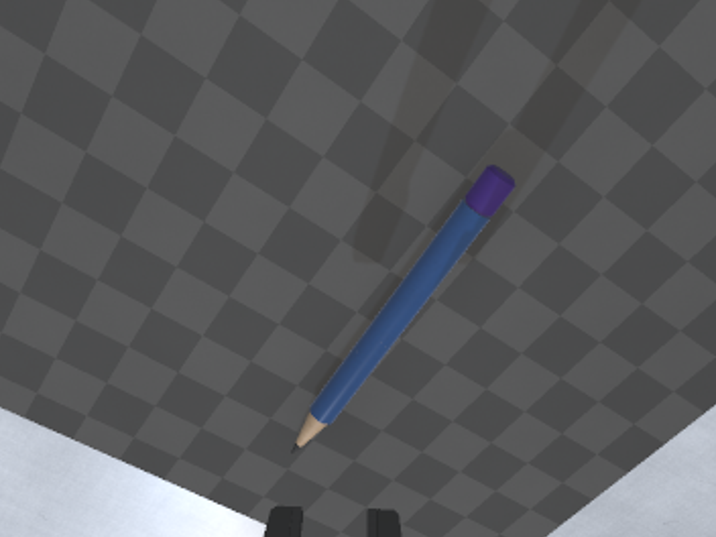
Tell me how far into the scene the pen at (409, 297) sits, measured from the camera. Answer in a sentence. The pen at (409, 297) sits 16 centimeters from the camera.
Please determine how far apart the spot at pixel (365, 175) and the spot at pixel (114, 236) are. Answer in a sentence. Measured point to point, the spot at pixel (365, 175) and the spot at pixel (114, 236) are 6.9 centimeters apart.
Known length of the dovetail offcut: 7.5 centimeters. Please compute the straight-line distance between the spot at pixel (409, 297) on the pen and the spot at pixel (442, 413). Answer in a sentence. Going straight from the spot at pixel (409, 297) on the pen to the spot at pixel (442, 413) covers 5 centimeters.
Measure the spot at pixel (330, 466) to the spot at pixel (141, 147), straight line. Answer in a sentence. A string stretched from the spot at pixel (330, 466) to the spot at pixel (141, 147) would measure 11.8 centimeters.
